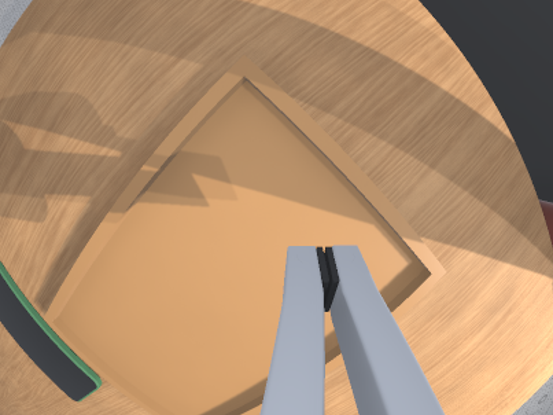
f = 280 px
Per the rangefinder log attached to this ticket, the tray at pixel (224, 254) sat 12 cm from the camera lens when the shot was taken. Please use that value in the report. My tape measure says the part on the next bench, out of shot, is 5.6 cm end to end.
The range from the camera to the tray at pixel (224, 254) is 12 cm.
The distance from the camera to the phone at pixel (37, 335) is 13.2 cm.
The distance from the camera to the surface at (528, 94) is 15.9 cm.
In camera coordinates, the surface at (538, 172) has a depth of 20.8 cm.
